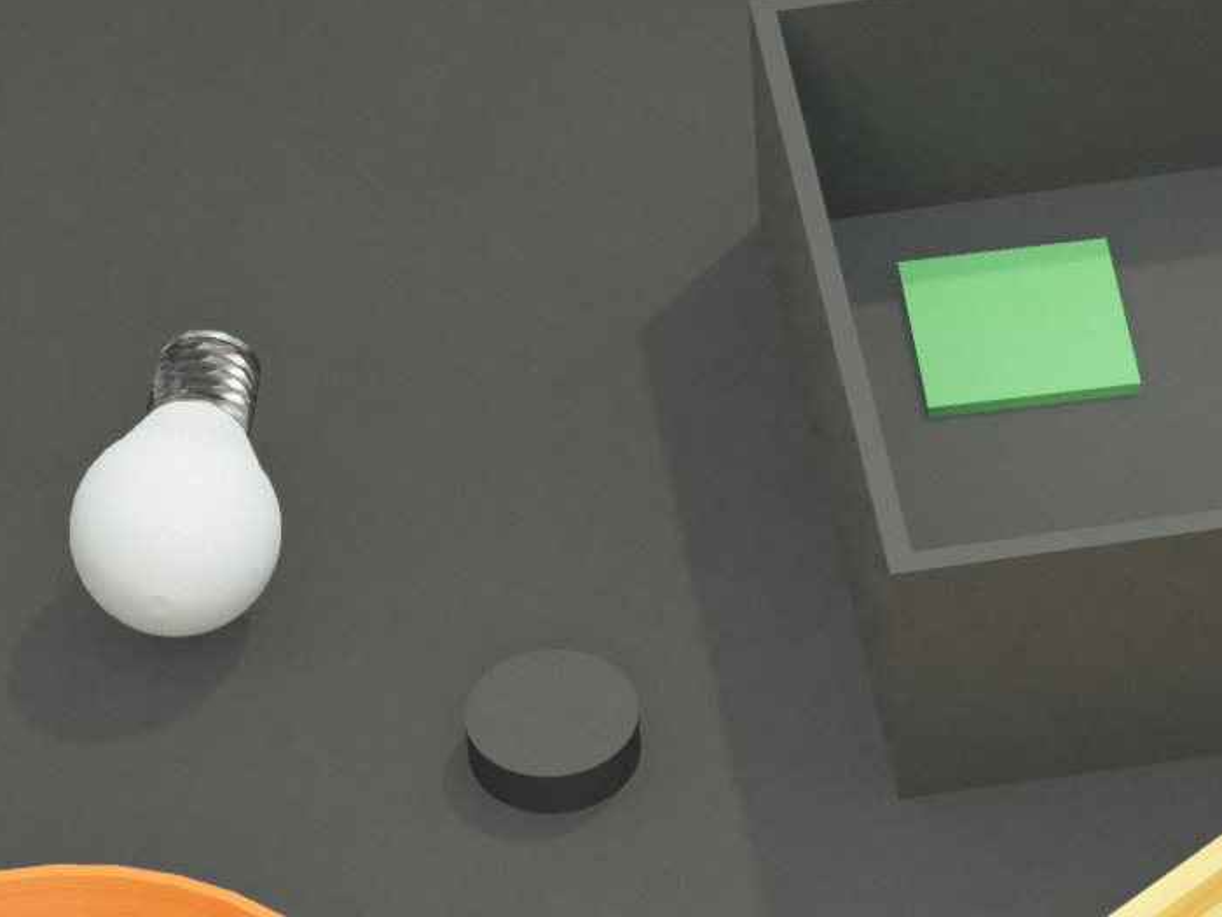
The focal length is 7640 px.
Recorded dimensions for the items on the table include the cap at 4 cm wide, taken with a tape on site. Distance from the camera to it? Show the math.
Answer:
True span = 4.0 cm (from the question)
Edges: (466, 731), (639, 731)
Apparent span = 639 − 466 = 173 px
Depth = focal length × true span ÷ apparent span = 7640 × 4.0 ÷ 173 = 176.6 cm
